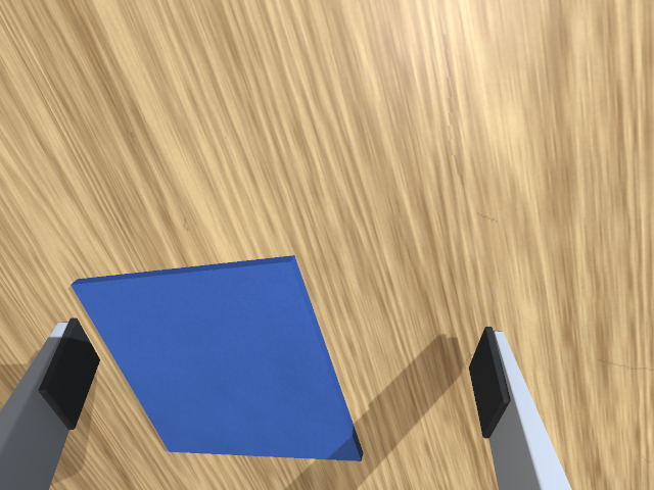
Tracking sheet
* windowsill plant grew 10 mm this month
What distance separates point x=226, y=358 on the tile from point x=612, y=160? 114 mm
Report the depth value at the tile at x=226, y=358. 155 mm
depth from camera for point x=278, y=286 135 mm
